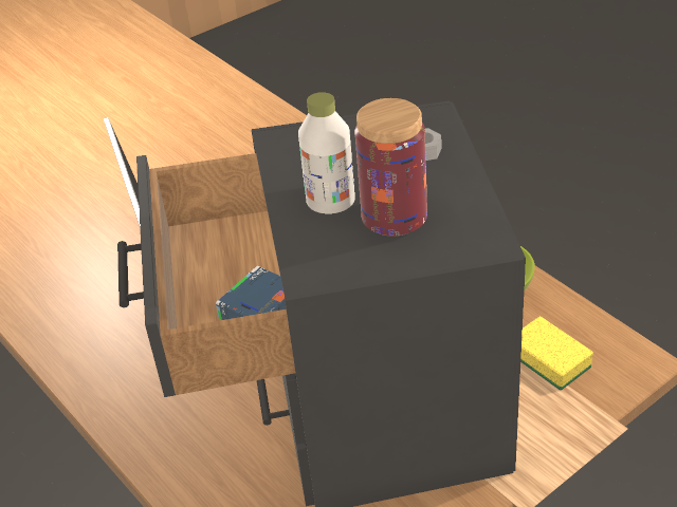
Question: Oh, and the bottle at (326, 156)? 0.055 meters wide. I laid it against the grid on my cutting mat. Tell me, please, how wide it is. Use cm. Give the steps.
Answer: Actual size = 5.5 cm (given)
Answer: 5.5 cm
